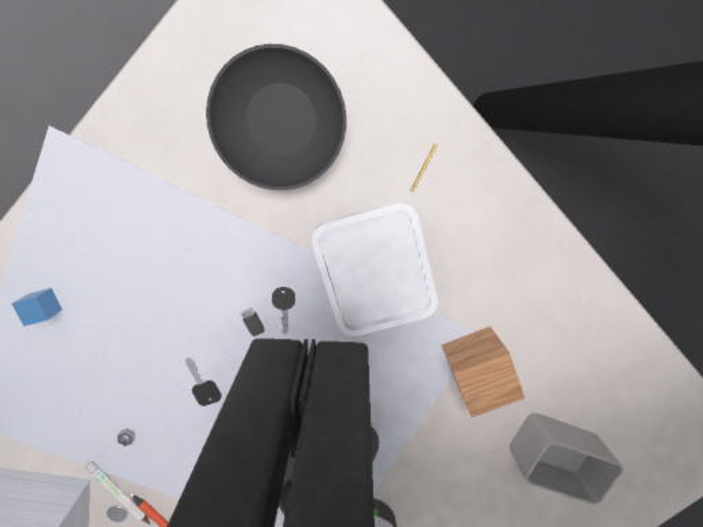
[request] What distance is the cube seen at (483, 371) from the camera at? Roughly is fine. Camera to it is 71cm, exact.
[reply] It's 71cm, as stated.
